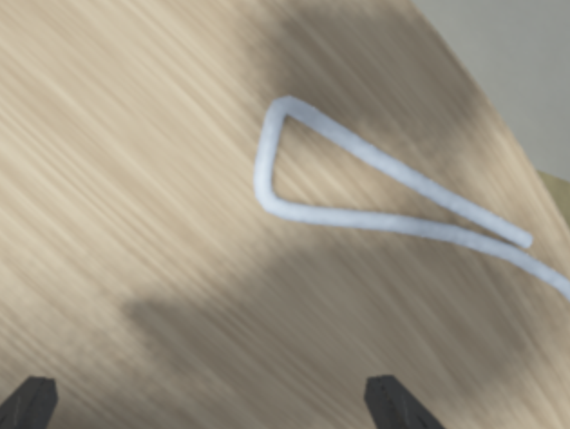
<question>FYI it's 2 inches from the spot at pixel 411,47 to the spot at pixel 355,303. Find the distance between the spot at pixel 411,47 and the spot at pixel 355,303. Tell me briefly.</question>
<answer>It comes to 2 inches.</answer>
